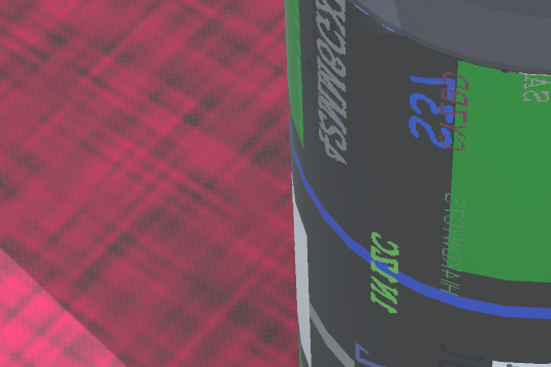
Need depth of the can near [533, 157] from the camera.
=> ~26 centimeters.
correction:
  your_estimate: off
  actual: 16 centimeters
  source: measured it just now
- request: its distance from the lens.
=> 16 centimeters.
